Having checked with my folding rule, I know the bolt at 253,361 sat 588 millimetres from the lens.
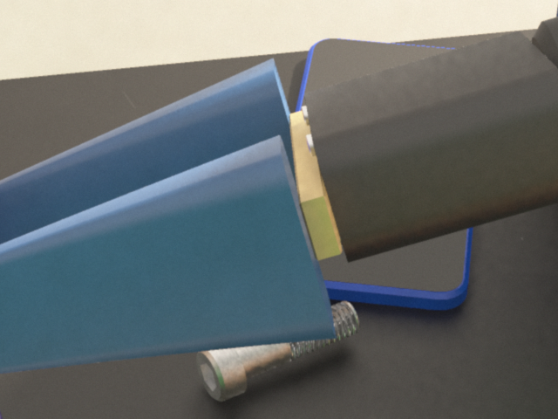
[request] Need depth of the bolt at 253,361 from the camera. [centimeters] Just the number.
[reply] 58.8
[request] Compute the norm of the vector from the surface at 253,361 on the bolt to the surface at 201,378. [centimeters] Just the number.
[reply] 2
